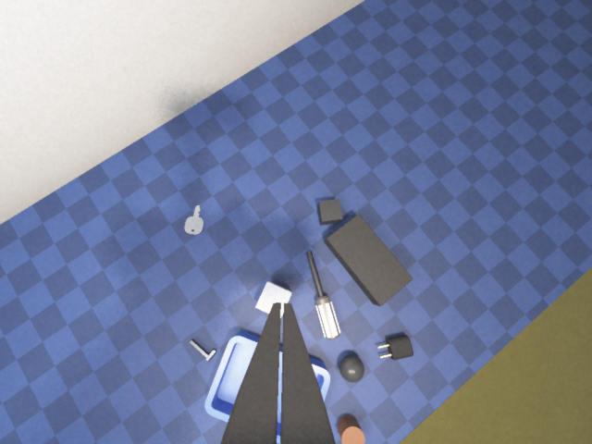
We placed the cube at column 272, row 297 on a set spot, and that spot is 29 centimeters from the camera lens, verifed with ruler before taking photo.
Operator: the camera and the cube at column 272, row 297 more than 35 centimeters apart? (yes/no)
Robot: No.
